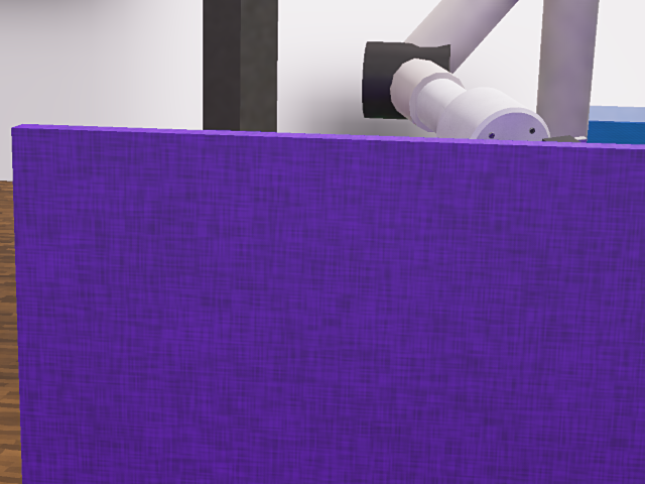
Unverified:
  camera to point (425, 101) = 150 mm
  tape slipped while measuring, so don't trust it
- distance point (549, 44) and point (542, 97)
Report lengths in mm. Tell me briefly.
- They're about 60 mm apart.
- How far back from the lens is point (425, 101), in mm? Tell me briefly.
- I'd estimate 1072 mm.
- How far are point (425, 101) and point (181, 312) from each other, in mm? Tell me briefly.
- Close to 390 mm.
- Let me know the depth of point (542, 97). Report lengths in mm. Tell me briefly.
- Around 1295 mm.
